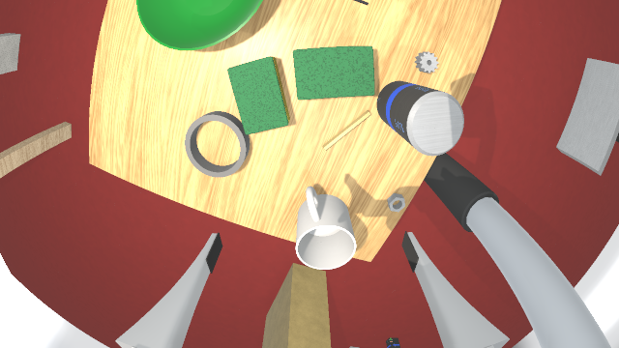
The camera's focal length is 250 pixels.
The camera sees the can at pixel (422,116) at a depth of 8.4 inches.
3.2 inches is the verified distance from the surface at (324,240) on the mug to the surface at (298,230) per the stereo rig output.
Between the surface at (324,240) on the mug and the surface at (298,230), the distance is 3.2 inches.
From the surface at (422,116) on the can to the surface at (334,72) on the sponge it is 4.7 inches.
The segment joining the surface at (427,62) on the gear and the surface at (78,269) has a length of 113.3 inches.
